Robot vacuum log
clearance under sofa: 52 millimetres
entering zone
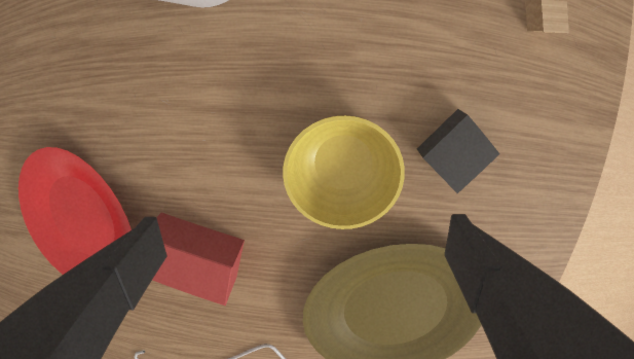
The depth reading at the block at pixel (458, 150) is 243 millimetres.
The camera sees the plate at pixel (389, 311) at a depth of 333 millimetres.
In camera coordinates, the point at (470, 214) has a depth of 288 millimetres.
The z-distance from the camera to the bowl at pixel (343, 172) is 276 millimetres.
